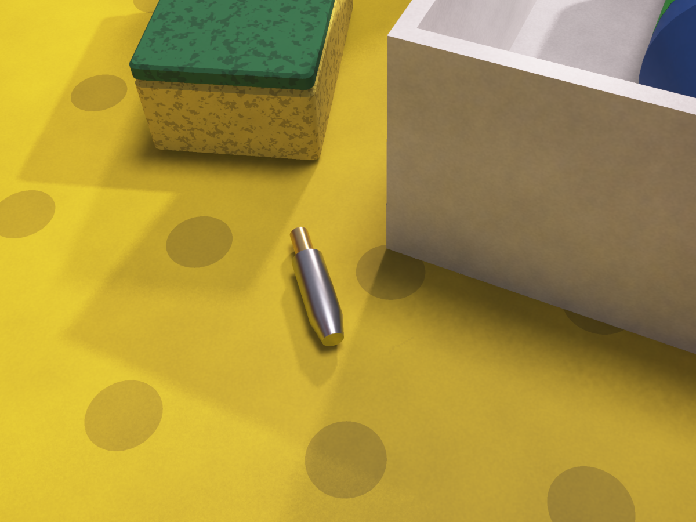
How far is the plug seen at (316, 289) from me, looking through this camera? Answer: 21.3 centimeters
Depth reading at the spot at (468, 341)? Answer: 21.1 centimeters
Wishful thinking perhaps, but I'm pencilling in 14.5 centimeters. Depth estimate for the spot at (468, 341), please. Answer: 21.1 centimeters
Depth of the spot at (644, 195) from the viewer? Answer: 17.5 centimeters
